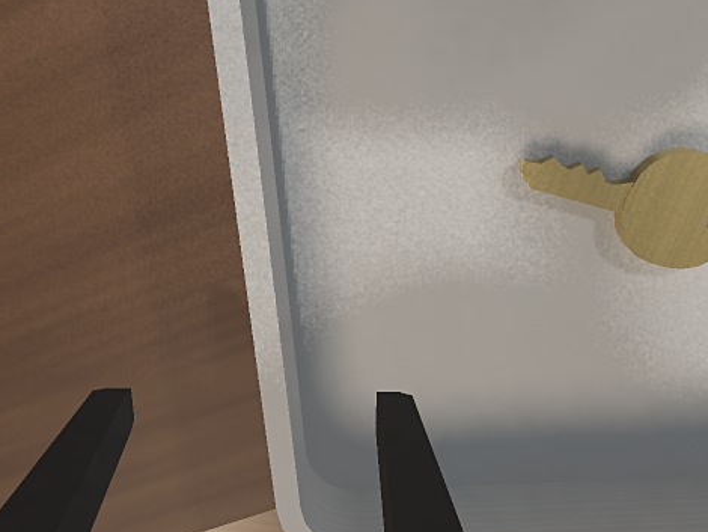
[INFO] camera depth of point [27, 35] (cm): 13
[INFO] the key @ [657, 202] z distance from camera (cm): 14
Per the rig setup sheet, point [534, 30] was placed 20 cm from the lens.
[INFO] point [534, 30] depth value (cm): 20
